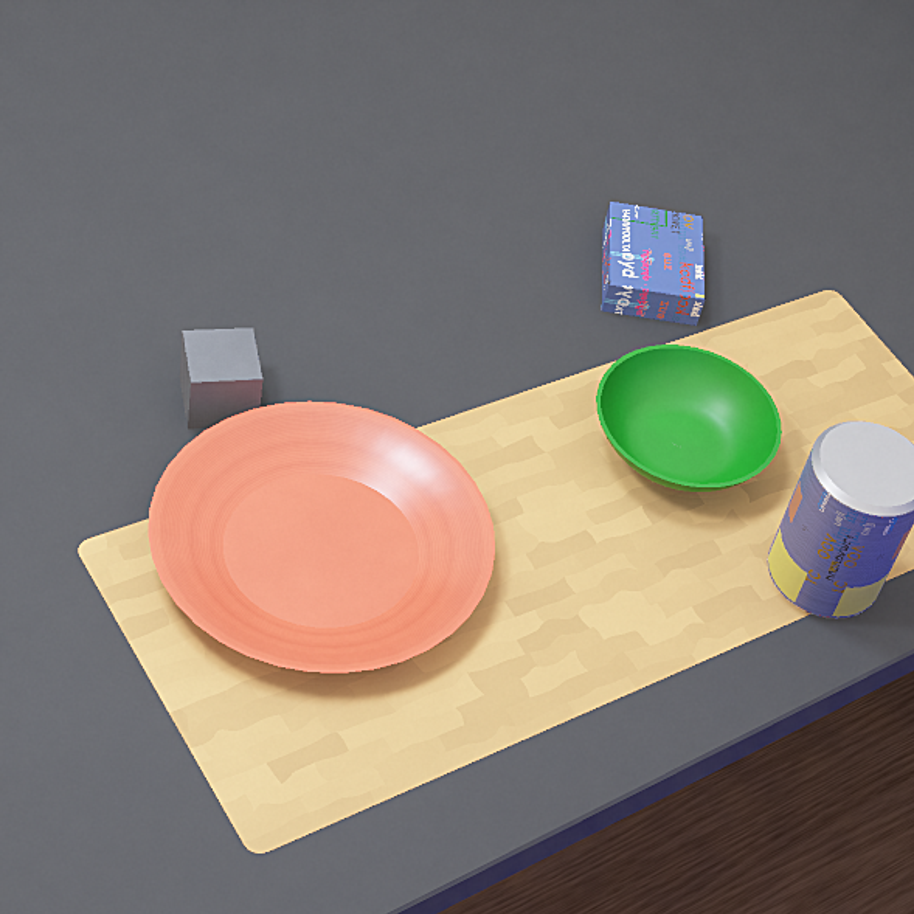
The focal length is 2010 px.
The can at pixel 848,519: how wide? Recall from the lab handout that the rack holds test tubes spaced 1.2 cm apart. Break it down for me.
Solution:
Depth ≈ 120.6 cm
Opposite edges: (793, 492), (901, 546)
Apparent span = sqrt((901 - 793)^2 + (546 - 492)^2) = 121 px
True span = depth * apparent span / focal length = 120.6 * 121 / 2010 = 7.3 cm
